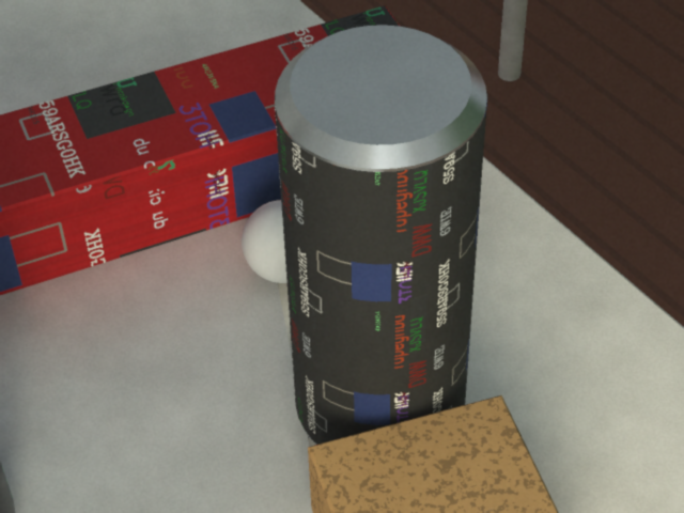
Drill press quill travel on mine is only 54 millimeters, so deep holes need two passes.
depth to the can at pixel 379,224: 364 millimeters
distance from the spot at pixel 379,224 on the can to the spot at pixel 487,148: 1396 millimeters
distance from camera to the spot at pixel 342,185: 357 millimeters
